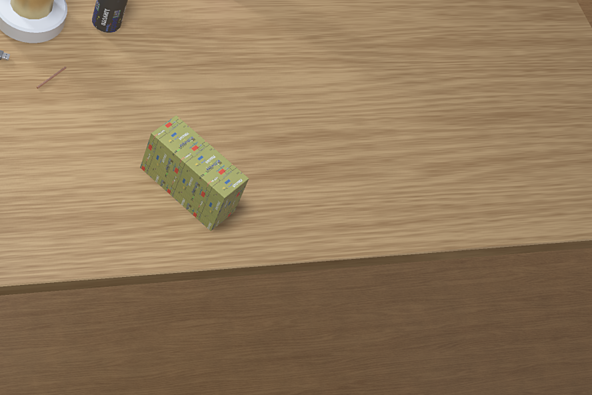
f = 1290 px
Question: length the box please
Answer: 0.18 m.

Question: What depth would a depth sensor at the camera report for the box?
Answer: 2.02 m.

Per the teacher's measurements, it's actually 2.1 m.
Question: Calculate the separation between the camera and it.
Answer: 2.1 m.

